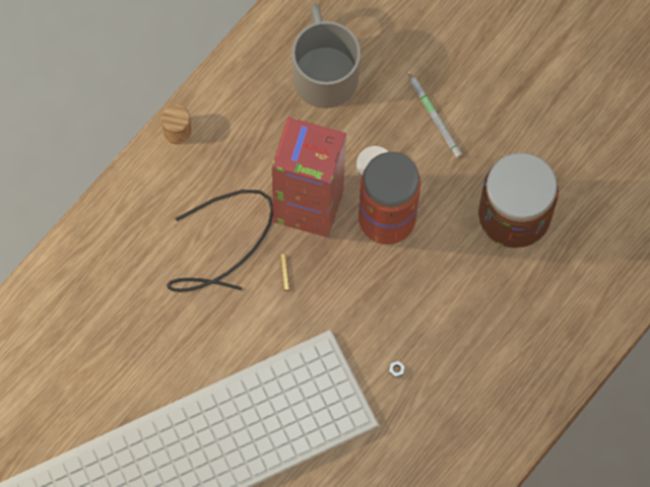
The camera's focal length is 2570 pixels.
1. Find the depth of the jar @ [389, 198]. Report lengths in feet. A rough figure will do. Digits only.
10
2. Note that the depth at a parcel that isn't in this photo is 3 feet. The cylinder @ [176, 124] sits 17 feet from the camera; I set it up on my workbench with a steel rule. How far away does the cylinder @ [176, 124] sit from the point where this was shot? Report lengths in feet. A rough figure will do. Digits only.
17
